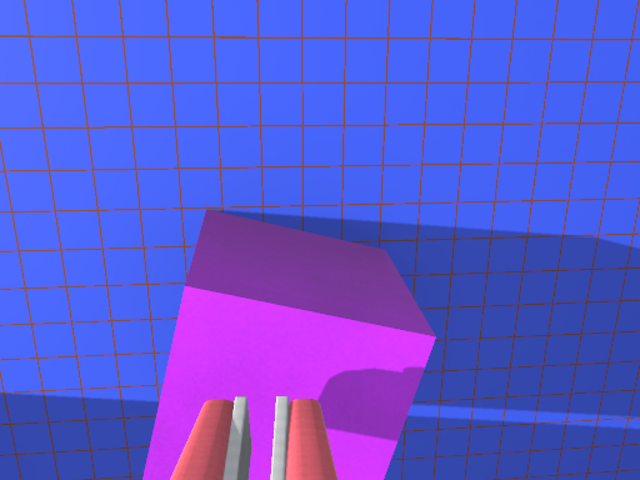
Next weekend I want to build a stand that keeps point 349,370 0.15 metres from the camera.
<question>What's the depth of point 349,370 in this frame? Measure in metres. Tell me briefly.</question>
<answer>Roughly 0.124 metres from the viewpoint.</answer>
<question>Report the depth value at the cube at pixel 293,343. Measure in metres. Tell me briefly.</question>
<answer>Roughly 0.121 metres.</answer>
